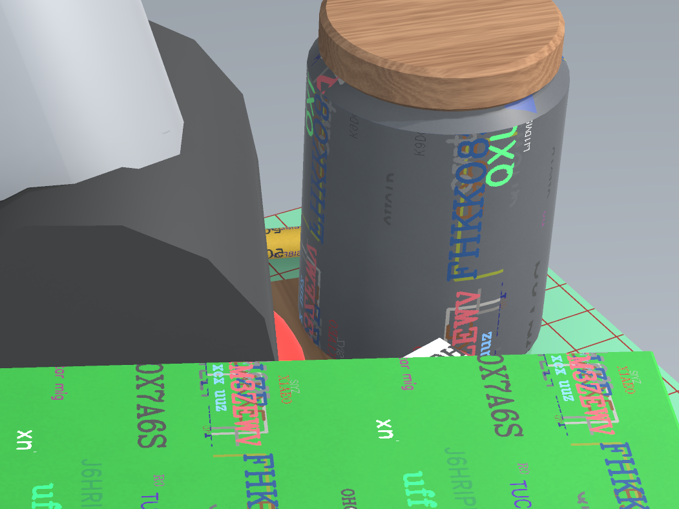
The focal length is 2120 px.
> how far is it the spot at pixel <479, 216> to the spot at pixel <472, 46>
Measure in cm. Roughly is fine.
5 centimetres
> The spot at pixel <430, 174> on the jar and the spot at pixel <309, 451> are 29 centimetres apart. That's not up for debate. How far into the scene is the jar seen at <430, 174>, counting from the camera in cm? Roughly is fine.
66 centimetres
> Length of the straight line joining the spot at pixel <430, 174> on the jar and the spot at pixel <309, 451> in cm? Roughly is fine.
29 centimetres
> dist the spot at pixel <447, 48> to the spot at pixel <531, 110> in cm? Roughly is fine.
3 centimetres
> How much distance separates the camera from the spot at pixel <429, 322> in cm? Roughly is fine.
69 centimetres
